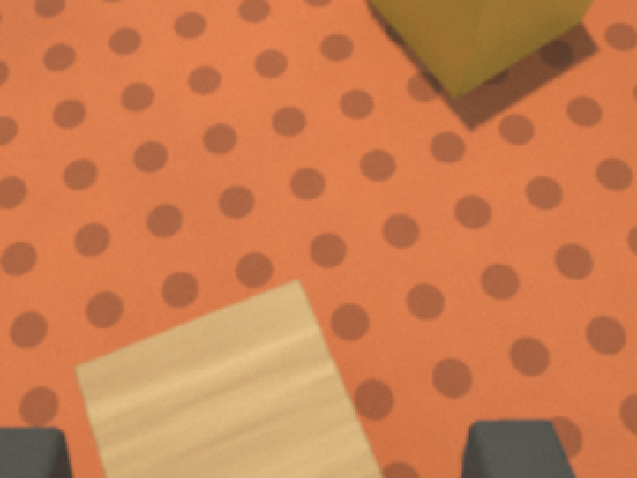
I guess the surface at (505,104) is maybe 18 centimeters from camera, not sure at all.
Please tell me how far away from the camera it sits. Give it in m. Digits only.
0.229

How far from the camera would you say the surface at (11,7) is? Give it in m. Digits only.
0.242

